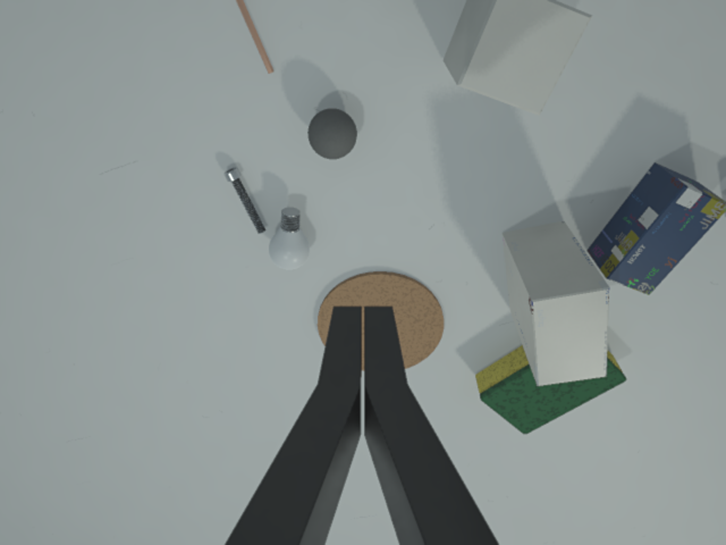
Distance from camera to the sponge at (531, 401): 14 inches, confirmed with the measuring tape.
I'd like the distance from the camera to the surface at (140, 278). about 13.4 inches
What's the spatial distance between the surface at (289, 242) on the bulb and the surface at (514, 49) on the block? about 6.4 inches
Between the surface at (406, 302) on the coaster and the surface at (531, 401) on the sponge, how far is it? about 4.8 inches
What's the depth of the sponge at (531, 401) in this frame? 14 inches
